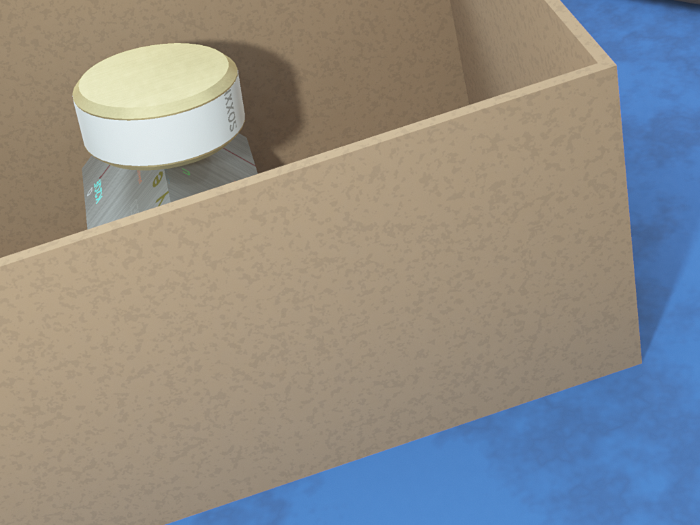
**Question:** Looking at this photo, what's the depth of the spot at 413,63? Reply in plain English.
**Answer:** Estimated at 72.4 centimeters.

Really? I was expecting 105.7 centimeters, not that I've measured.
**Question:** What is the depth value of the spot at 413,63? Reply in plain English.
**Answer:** Around 72.4 centimeters.

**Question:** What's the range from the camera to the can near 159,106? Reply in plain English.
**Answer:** Somewhere near 56 centimeters.

